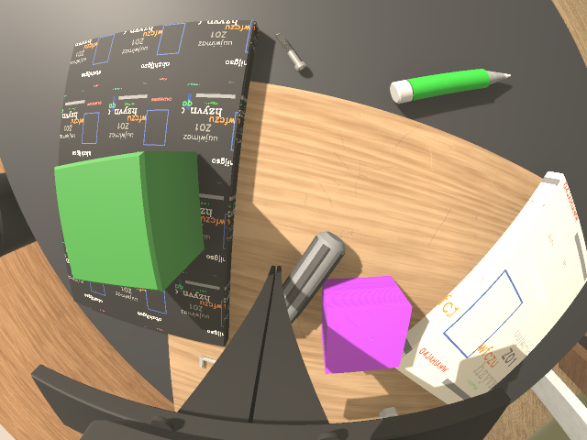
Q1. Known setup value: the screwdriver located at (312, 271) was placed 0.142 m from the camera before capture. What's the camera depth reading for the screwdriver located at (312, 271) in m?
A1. 0.142 meters

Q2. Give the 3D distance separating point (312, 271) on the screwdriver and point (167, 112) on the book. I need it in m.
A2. 0.121 meters

